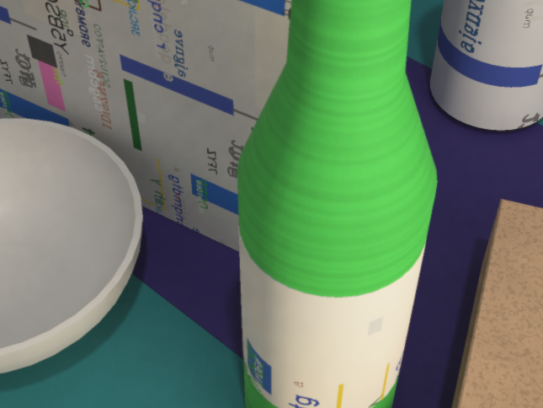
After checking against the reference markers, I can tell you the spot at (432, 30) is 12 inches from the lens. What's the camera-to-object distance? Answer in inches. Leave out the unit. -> 12
